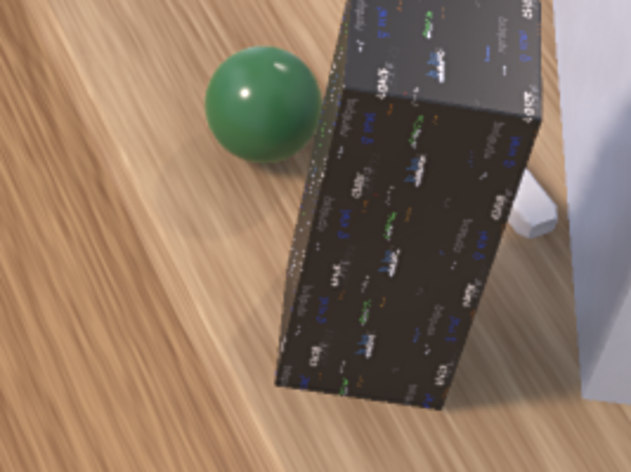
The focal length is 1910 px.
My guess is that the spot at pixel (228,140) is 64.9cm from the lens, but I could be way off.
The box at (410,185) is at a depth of 74.1cm.
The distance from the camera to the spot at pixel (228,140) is 90.2cm.
